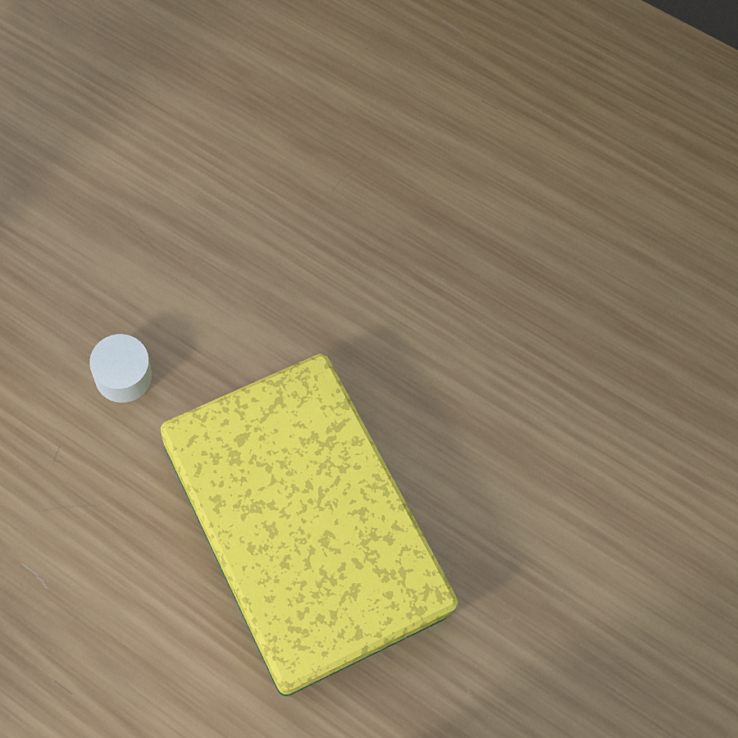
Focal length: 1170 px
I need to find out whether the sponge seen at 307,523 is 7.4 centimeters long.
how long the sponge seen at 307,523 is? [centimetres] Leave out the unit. 11.4
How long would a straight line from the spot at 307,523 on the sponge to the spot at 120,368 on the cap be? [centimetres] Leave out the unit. 10
